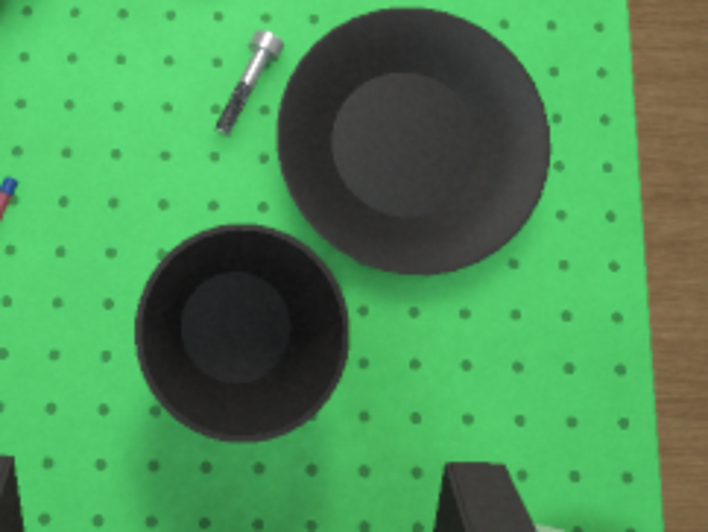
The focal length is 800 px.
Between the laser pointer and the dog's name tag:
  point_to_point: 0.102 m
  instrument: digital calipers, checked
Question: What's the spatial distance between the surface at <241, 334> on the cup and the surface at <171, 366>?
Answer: Looks like 0.06 m.

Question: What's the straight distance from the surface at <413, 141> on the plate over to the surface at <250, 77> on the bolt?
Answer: Roughly 0.097 m in a straight line.

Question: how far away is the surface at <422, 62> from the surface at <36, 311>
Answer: Just about 0.25 m.

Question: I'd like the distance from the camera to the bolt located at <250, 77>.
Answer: Depth: 0.425 m.

